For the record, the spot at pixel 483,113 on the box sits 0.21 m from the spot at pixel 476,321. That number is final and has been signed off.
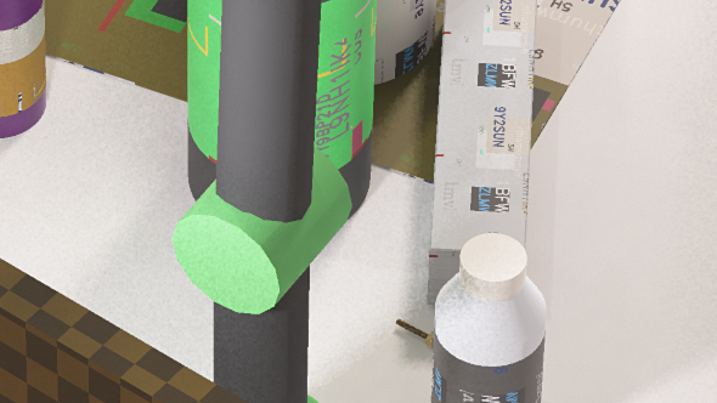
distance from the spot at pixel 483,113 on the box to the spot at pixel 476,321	0.21 m.
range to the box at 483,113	3.26 m.
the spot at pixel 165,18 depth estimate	3.37 m.
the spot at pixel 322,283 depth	3.24 m.
